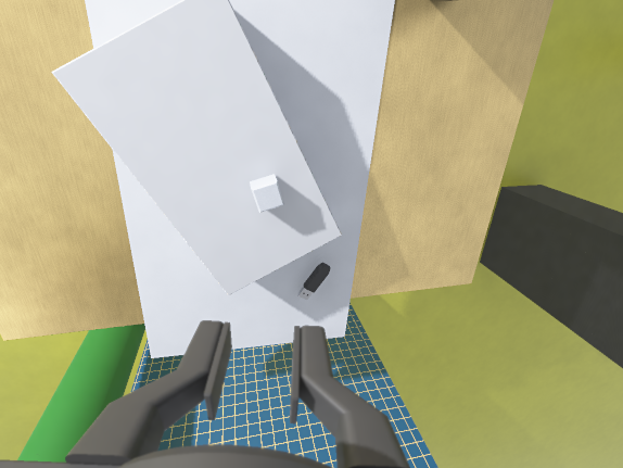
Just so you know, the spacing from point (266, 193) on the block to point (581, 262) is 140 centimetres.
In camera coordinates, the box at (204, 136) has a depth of 22 centimetres.
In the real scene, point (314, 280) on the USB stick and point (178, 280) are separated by 15 centimetres, point to point.
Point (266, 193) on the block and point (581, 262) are 140 centimetres apart.
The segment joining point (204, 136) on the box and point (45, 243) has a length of 20 centimetres.
